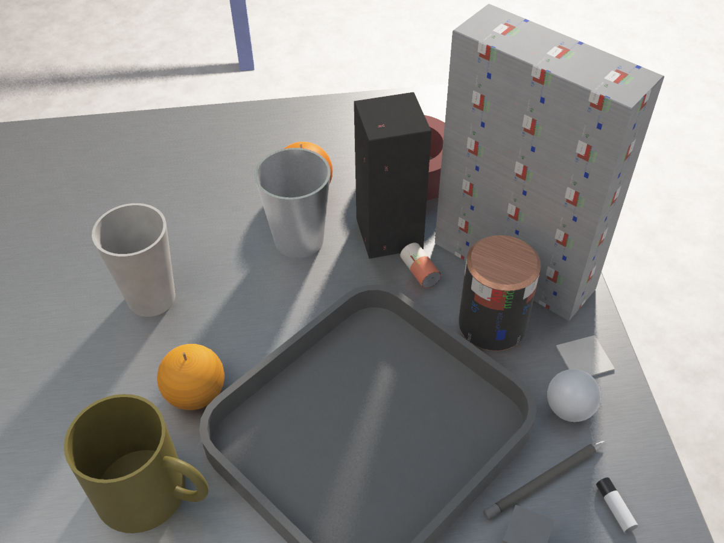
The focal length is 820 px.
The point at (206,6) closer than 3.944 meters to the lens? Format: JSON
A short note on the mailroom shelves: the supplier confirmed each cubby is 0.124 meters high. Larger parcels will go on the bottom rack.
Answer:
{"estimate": true}
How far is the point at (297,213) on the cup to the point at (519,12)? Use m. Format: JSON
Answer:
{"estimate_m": 2.106}
